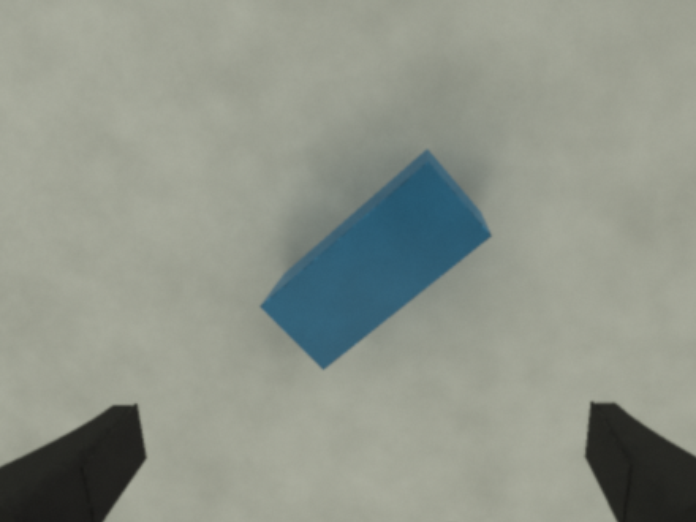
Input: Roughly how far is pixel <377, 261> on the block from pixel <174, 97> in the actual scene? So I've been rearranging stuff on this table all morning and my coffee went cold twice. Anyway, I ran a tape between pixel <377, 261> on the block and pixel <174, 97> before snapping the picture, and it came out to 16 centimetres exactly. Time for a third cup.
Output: 16 centimetres
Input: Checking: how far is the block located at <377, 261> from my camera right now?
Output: 29.9 centimetres
